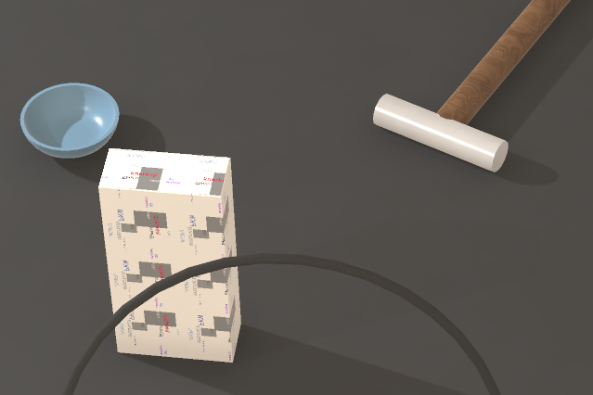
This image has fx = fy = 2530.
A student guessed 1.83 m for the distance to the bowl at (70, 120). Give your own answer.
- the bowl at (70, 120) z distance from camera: 2.08 m
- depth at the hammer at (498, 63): 2.08 m
